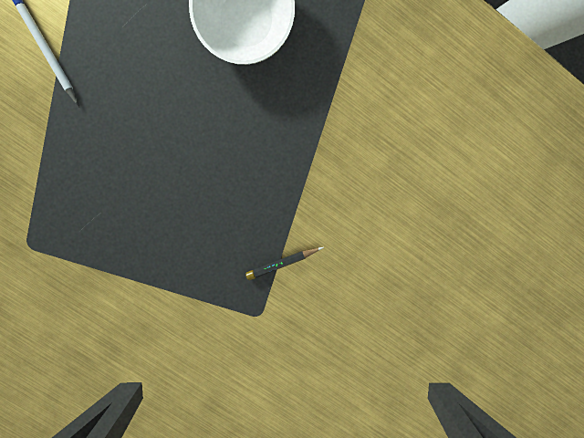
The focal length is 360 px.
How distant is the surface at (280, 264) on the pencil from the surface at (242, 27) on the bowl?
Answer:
It comes to 24.7 cm.
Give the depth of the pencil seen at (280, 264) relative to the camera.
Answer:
About 40.4 cm from the camera.
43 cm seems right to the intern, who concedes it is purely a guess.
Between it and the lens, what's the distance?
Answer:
That's 40.4 cm.
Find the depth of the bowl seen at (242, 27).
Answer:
Somewhere near 36.2 cm.
